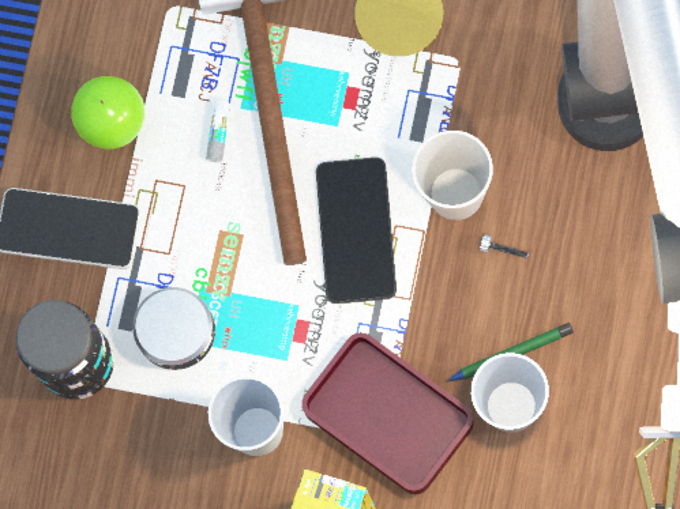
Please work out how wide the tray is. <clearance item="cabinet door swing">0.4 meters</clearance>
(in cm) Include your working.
Depth ≈ 287.3 cm
Edges: (357, 454), (418, 371)
Span in pixels = √((418 - 357)² + (454 - 371)²) = 103 px
Focal length ≈ 2690 px
Actual span = depth × span in pixels / focal length = 287.3 × 103 / 2690 = 11.0 cm
